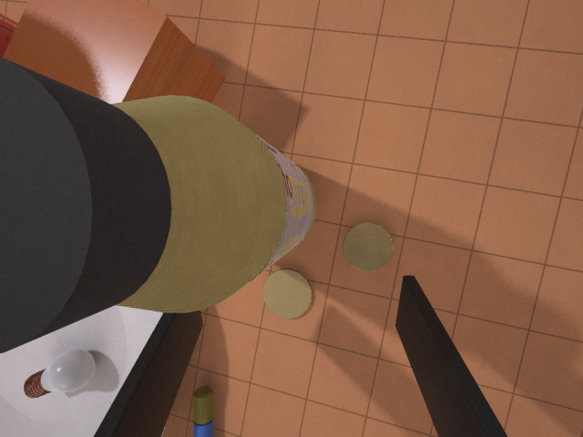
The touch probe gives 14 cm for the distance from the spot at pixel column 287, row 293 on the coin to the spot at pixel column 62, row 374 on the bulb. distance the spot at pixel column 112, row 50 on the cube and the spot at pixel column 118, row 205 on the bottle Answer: 12.8 cm
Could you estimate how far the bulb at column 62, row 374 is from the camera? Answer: 18.7 cm
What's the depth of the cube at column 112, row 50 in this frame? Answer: 13.4 cm
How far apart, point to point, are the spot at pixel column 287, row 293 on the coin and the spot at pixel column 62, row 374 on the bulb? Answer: 14 cm
